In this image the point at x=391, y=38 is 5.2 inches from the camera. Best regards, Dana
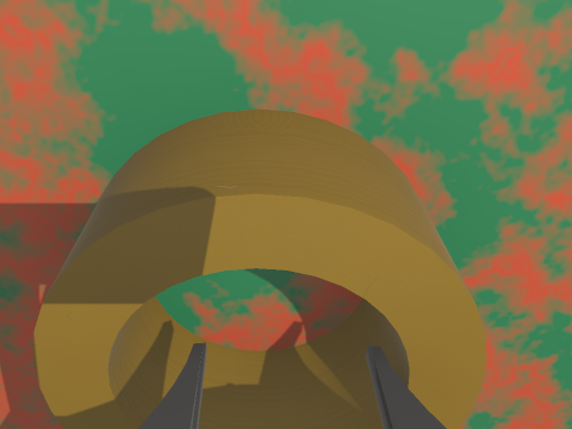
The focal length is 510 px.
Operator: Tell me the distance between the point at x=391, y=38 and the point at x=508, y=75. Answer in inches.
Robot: About 1.3 inches
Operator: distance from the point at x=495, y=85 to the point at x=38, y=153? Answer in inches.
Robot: About 5.1 inches
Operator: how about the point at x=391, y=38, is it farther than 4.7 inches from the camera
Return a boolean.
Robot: True
